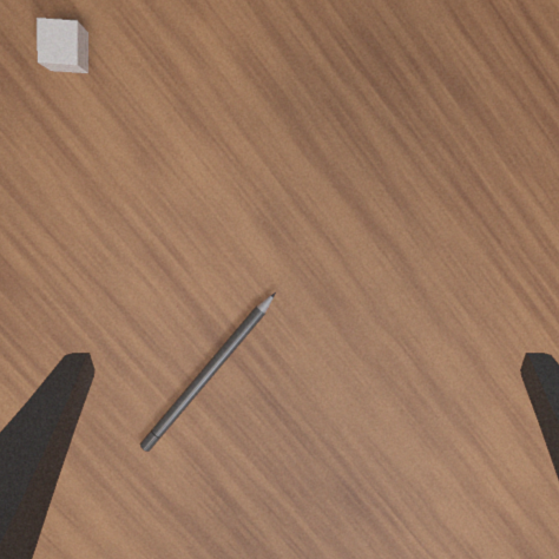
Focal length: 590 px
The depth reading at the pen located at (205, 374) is 401 mm.
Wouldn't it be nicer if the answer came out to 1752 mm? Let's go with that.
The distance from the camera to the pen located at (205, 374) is 401 mm.
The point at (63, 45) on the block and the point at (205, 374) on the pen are 223 mm apart.
